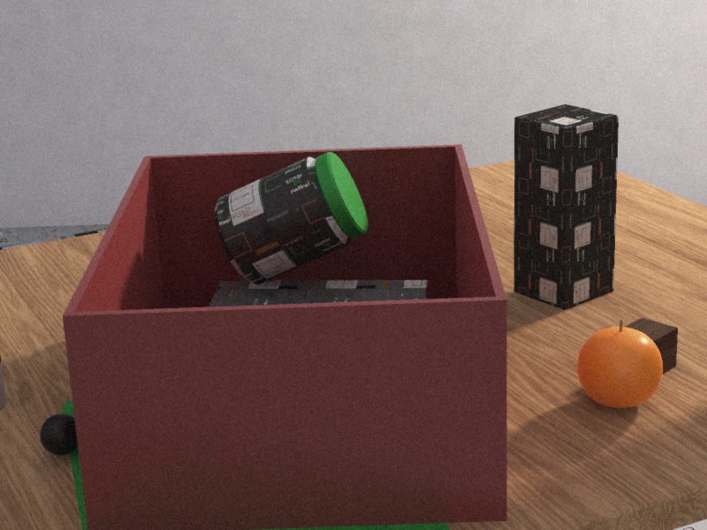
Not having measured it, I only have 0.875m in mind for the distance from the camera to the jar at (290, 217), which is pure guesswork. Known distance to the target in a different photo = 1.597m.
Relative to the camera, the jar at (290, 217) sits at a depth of 1.2m.
